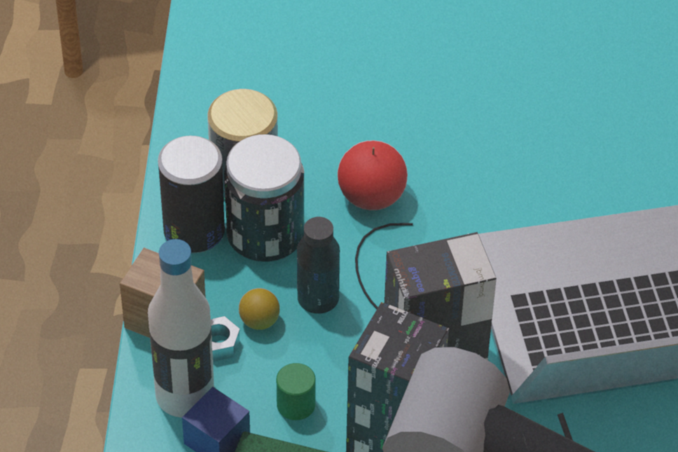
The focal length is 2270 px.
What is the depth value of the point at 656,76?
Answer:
8.5 ft
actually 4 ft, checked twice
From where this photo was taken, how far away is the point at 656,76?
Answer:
4 ft
